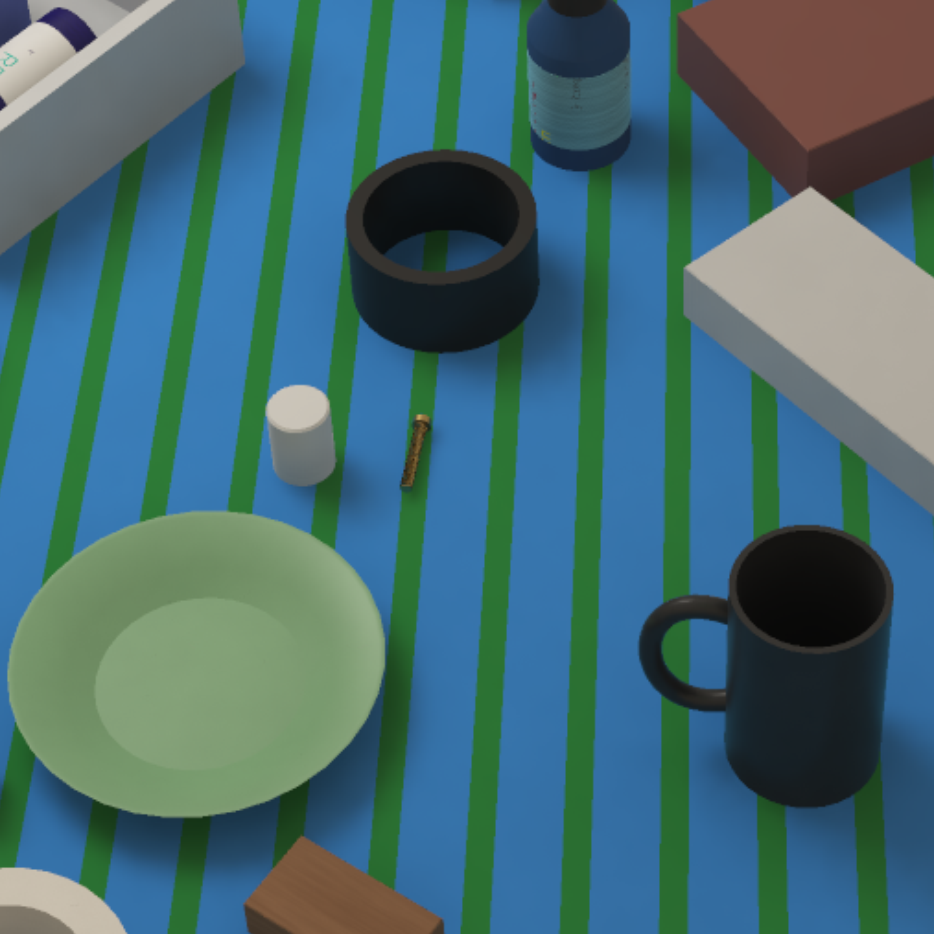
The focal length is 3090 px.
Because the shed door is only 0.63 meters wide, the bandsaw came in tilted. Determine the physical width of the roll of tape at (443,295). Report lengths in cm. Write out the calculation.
Distance ≈ 148.0 cm
Endpoints: (349, 254), (537, 247)
Apparent size = sqrt((537 - 349)^2 + (254 - 247)^2) = 188 px
Real size = distance * apparent size / focal length = 148.0 * 188 / 3090 = 9.0 cm
